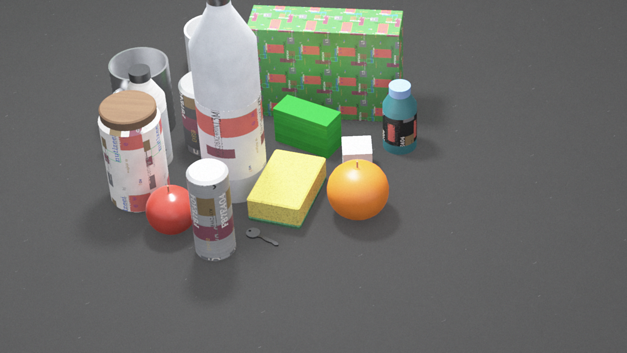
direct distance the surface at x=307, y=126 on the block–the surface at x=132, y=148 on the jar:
0.27 m
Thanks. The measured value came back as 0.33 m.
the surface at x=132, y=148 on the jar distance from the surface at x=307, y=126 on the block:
0.33 m
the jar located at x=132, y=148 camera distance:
2.17 m
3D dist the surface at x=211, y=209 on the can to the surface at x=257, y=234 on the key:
0.14 m
